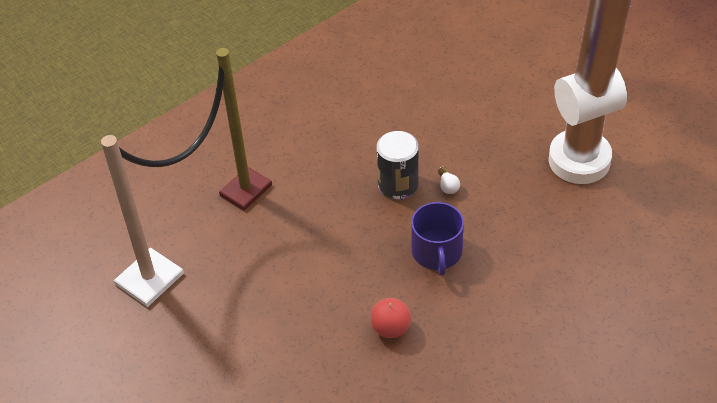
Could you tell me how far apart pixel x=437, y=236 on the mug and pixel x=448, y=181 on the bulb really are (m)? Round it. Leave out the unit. 0.1
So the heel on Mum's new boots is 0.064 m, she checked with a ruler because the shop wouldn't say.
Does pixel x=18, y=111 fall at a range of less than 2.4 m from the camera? no
